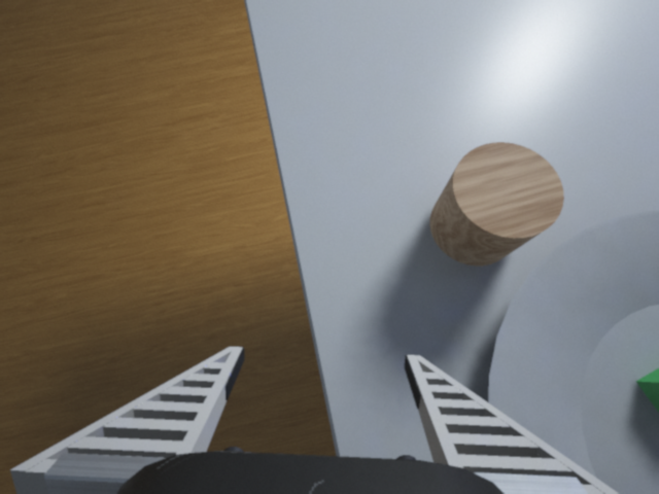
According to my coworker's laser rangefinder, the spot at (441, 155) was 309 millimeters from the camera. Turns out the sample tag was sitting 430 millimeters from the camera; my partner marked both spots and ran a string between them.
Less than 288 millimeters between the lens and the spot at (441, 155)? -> No.
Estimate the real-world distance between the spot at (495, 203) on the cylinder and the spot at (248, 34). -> 1588 millimeters.
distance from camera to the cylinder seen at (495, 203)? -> 222 millimeters.
